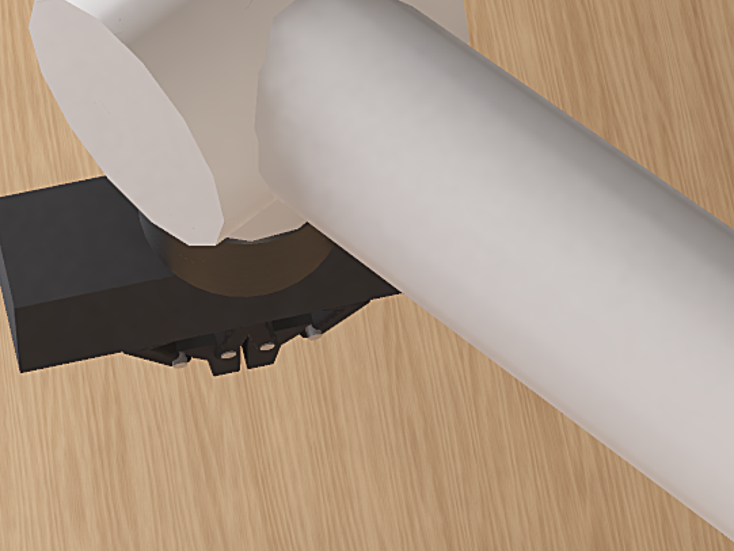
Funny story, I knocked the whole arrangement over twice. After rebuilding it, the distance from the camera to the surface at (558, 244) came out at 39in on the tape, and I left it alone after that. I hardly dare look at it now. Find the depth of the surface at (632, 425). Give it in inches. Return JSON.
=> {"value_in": 39}
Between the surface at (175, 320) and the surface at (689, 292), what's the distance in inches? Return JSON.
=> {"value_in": 11}
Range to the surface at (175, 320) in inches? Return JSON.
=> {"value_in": 48}
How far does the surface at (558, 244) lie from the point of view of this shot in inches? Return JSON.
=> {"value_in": 39}
